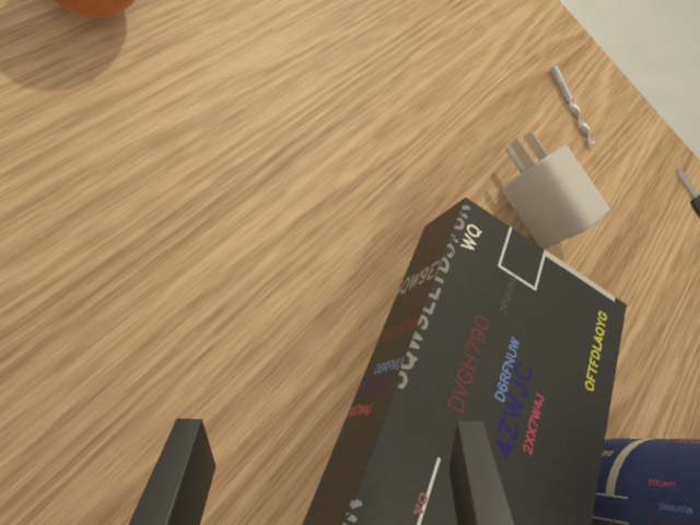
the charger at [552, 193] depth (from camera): 26.5 centimetres.
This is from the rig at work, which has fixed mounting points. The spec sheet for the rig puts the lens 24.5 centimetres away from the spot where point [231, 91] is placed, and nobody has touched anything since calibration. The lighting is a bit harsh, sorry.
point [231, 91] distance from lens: 24.5 centimetres.
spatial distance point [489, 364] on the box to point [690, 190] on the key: 26.8 centimetres.
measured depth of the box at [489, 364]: 20.8 centimetres.
